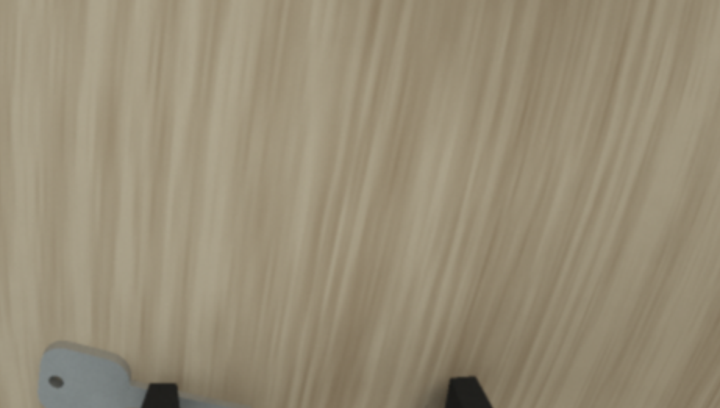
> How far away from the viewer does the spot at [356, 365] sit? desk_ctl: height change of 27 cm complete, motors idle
About 15.3 cm
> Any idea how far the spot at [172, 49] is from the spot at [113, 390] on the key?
About 8.3 cm
